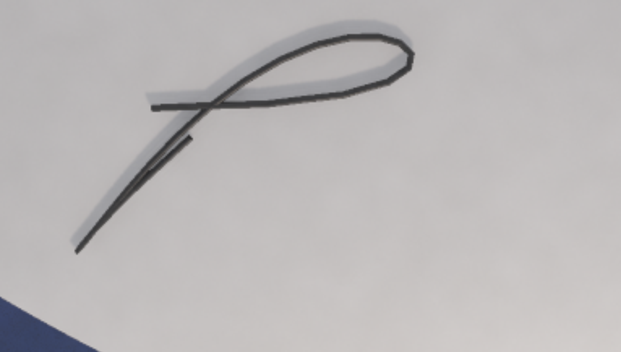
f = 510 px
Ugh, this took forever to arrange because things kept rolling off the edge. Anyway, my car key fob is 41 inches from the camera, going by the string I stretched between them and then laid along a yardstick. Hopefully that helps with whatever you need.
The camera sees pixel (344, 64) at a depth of 8.1 inches.
